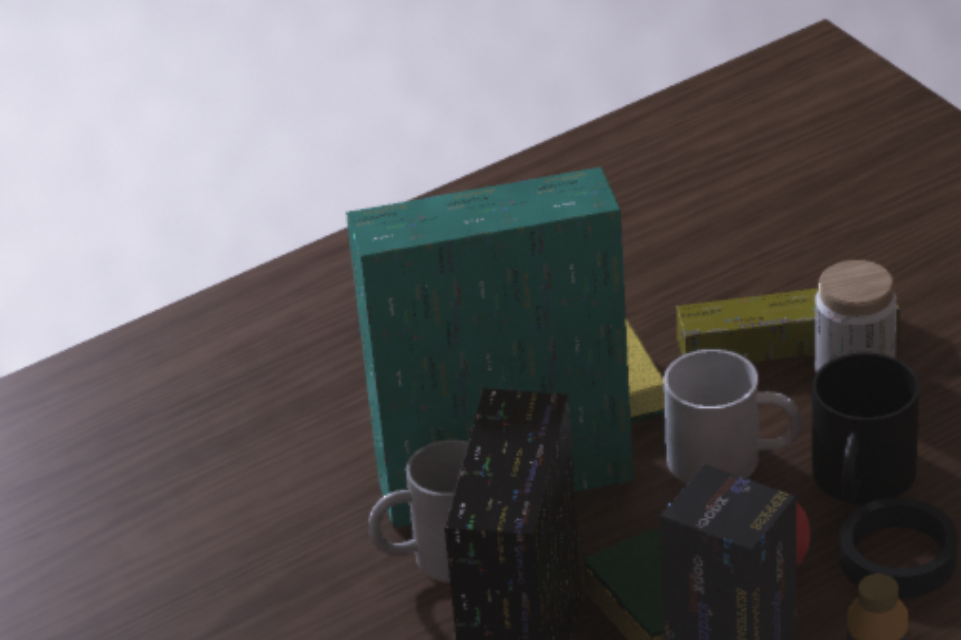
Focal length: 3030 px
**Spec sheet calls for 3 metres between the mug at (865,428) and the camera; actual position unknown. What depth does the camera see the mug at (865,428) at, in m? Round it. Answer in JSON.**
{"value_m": 2.4}

